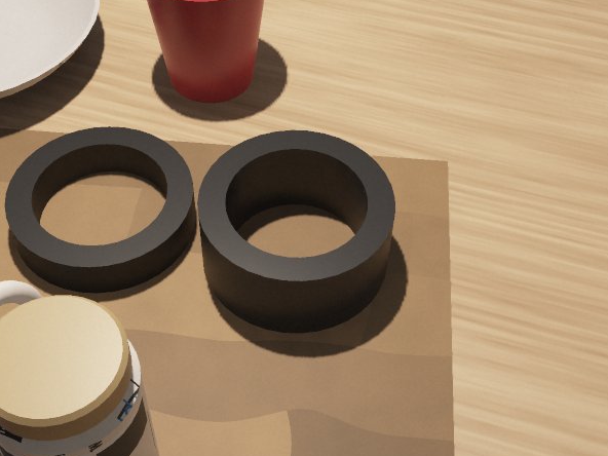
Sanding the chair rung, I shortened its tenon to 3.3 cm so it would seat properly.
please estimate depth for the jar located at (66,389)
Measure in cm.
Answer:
About 34.4 centimetres
